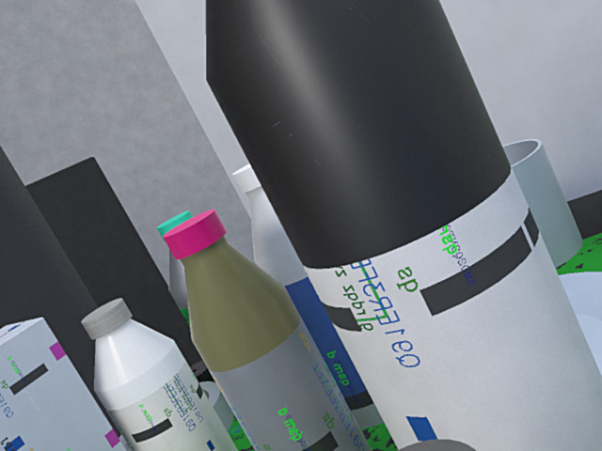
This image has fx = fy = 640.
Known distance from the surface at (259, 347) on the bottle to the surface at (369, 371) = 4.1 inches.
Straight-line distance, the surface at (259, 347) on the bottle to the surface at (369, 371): 4.1 inches.
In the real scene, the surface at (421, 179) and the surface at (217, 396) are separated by 17 inches, point to point.
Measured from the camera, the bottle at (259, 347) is 14.6 inches away.
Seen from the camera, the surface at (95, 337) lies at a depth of 19.3 inches.
